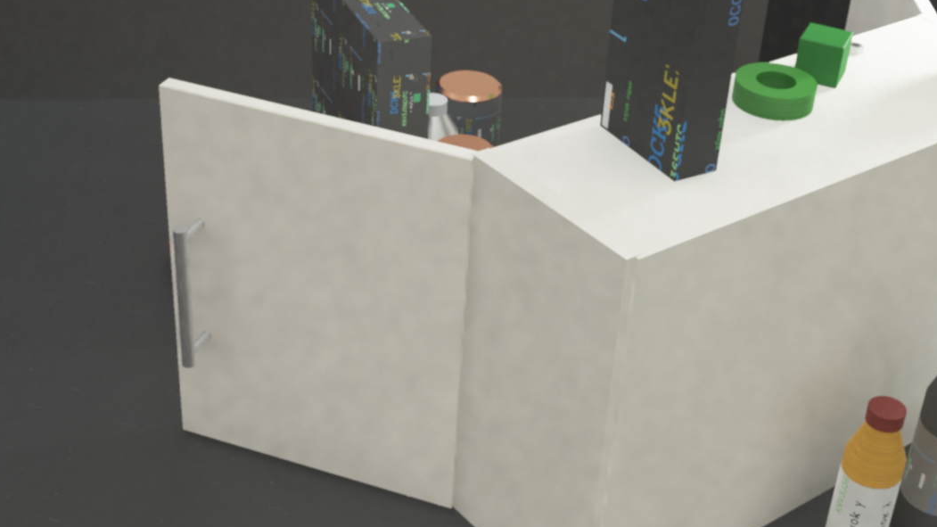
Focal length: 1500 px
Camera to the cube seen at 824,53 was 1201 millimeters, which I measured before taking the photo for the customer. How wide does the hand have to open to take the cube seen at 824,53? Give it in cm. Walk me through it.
Depth ≈ 120.1 cm (from the question)
Edge pixels: (798, 50), (847, 61)
Apparent size = sqrt((847 - 798)^2 + (61 - 50)^2) = 50 px
Real size = depth * apparent size / focal length = 120.1 * 50 / 1500 = 4.0 cm
